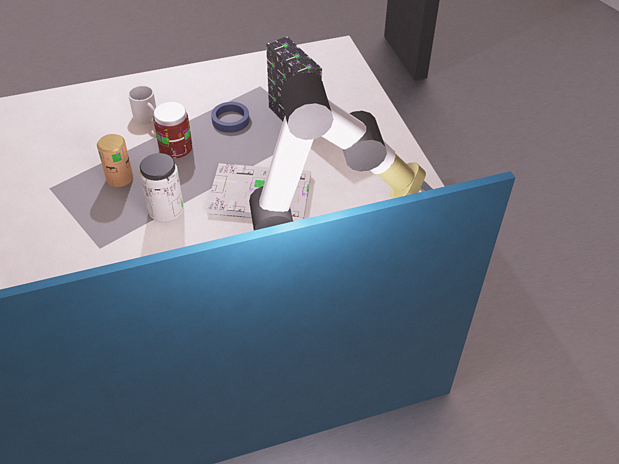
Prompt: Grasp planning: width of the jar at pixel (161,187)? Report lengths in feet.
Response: Around 0.3 feet

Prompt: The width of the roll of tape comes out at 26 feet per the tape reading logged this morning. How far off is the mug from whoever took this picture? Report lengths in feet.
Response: Around 6.2 feet

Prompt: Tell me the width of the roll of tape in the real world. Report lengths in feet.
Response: That 26 feet doesn't fit this picture. I'd estimate 0.3 feet.

